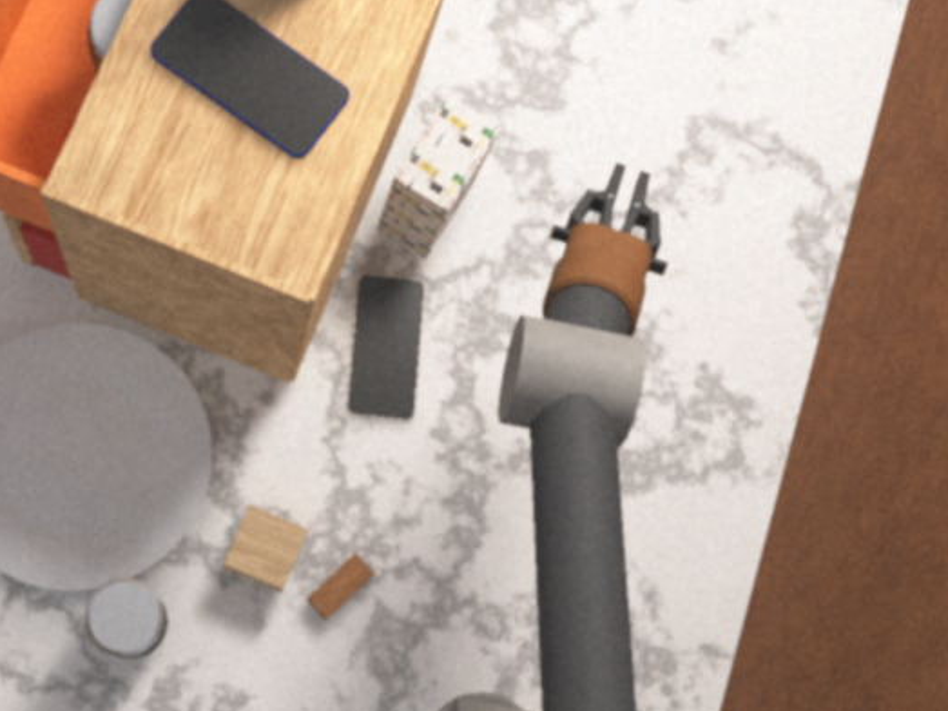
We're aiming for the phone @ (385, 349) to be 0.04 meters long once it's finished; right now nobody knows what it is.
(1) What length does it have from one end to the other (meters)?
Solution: Approx. 0.14 meters
